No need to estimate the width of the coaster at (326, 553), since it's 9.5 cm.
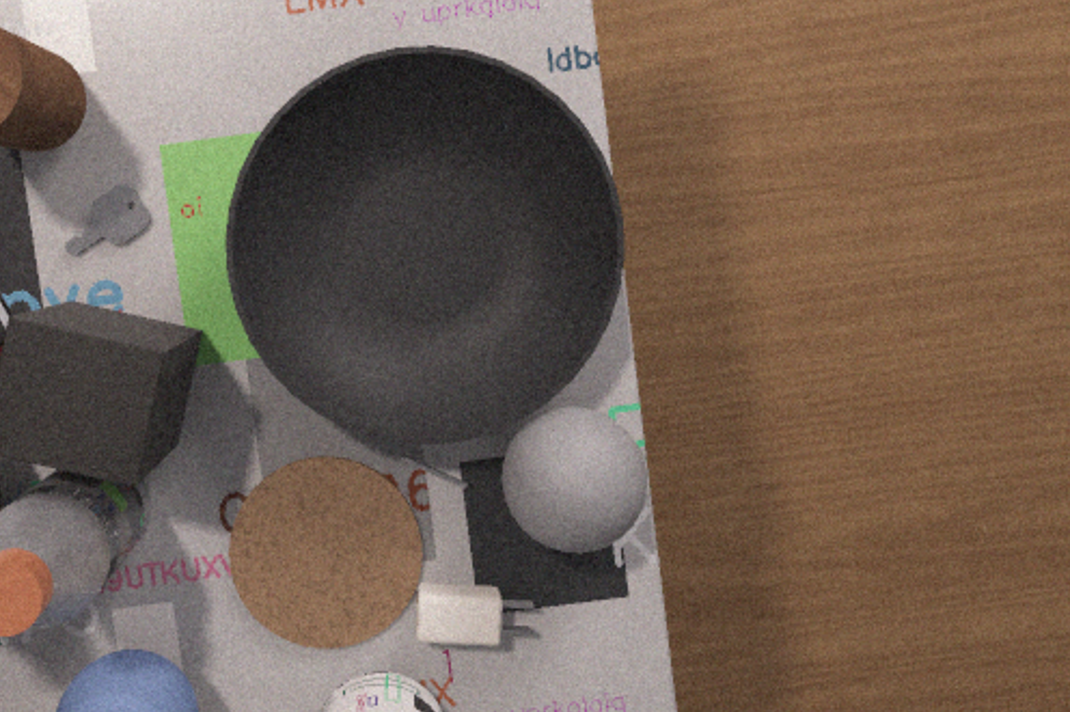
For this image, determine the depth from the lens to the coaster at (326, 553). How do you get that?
Actual size = 9.5 cm (given)
Edges: (240, 510), (410, 595)
Size in pixels = sqrt((410 - 240)^2 + (595 - 510)^2) = 190 px
Focal length ≈ 1040 px
Depth = focal length * actual size / size in pixels = 1040 * 9.5 / 190 = 52.0 cm
